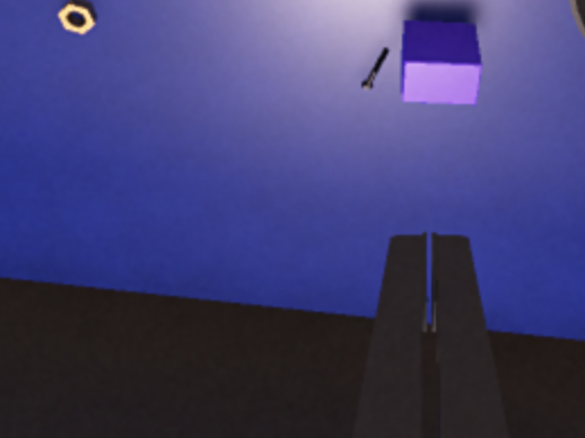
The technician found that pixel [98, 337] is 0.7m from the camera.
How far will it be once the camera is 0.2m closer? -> Going by the figure you gave, it's 0.5m.
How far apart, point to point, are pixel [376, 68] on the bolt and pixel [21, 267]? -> I get 0.309m.
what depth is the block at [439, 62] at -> 0.415m.
